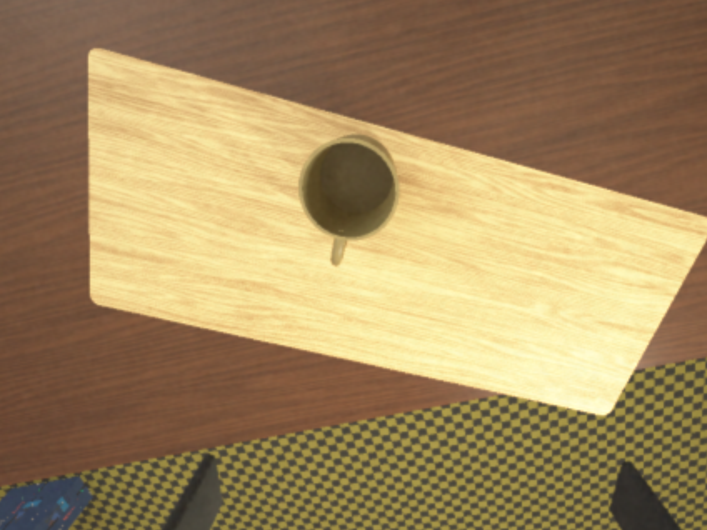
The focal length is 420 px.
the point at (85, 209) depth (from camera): 18.3 inches
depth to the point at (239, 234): 18.1 inches
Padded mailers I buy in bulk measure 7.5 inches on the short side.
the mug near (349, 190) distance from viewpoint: 17 inches
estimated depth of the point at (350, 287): 18.5 inches
